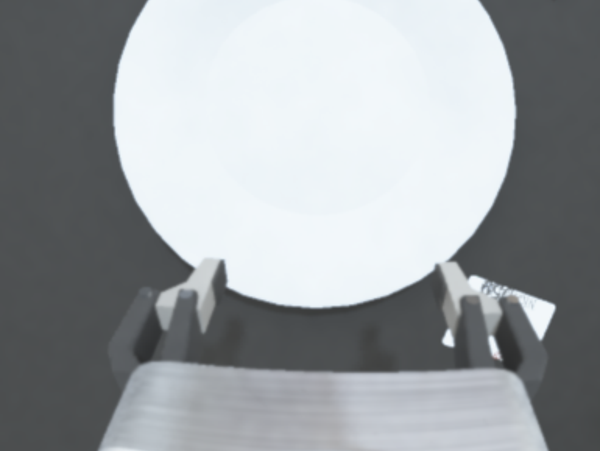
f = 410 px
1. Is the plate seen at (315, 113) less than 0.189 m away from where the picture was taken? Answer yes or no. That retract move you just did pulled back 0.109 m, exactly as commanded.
no
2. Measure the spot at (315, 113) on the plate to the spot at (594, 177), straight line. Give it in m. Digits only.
0.225
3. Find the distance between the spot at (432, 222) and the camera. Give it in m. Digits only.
0.246
